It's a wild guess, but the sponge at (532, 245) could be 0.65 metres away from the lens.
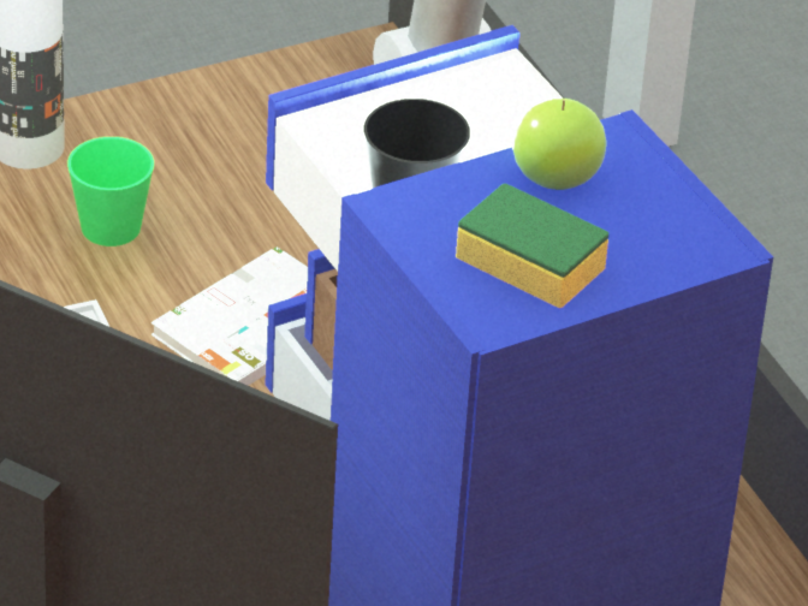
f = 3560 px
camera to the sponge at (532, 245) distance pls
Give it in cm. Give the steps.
Real size ≈ 11.3 cm
Edges: (467, 213), (596, 276)
Size in the image = √((596 - 467)² + (276 - 213)²) = 144 px
Distance from the camera = focal length × real size / size in the image = 3560 × 11.3 / 144 = 279.4 cm
